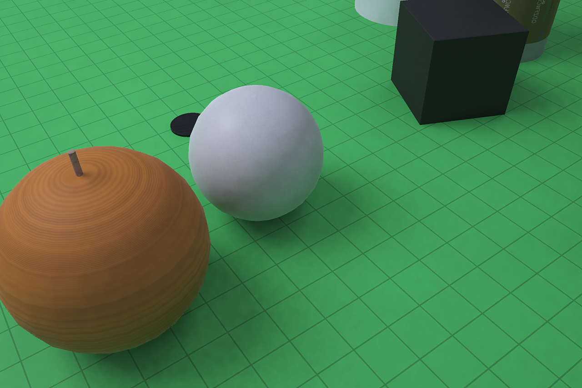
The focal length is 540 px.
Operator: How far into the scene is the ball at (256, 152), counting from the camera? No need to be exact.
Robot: Looks like 23 centimeters.
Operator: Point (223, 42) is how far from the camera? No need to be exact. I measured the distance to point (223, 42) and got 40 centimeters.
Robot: The answer is 40 centimeters.
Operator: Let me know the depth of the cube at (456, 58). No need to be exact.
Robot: It's 29 centimeters away.
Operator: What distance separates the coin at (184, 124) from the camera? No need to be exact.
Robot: The camera is 32 centimeters from the coin at (184, 124).
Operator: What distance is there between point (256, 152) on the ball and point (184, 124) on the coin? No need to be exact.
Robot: I get 11 centimeters.
